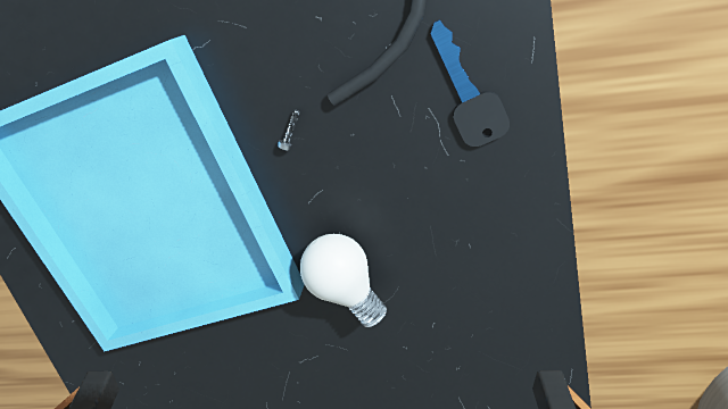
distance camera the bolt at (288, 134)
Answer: 23 cm
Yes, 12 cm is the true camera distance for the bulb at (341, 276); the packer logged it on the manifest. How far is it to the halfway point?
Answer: 6 cm
